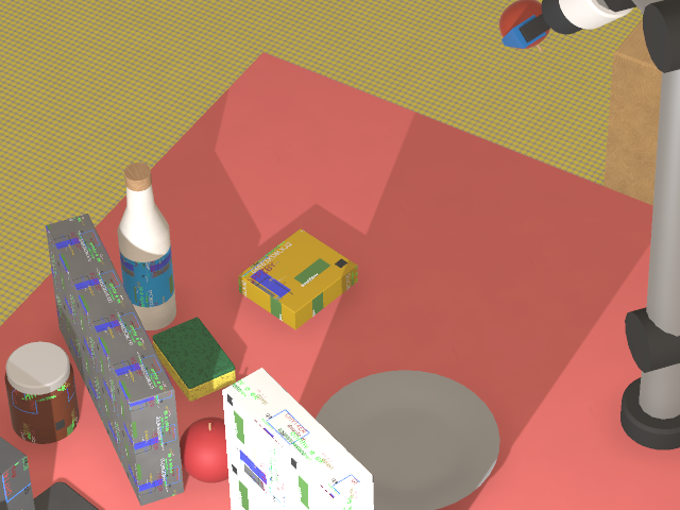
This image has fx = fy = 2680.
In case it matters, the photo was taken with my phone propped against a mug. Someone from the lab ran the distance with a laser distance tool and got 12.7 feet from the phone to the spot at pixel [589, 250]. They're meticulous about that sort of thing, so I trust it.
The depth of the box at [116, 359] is 11.3 feet.
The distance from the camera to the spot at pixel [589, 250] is 12.7 feet.
